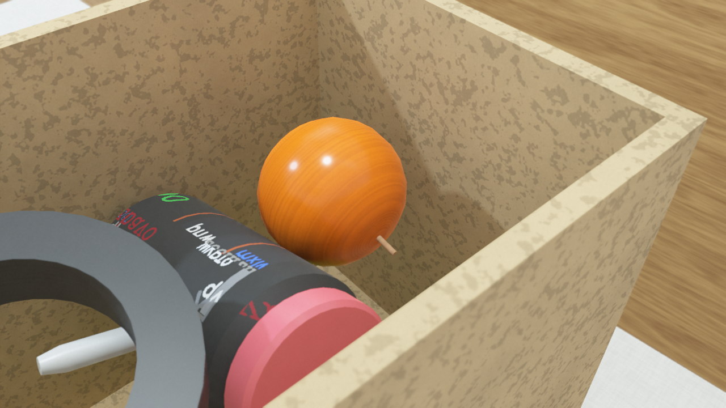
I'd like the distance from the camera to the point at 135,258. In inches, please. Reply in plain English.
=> The point at 135,258 has a depth from the camera of 8.3 in.
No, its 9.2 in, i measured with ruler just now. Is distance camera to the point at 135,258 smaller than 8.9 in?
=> no
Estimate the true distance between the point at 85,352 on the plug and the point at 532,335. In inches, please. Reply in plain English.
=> The straight-line distance between the point at 85,352 on the plug and the point at 532,335 is 6.1 in.
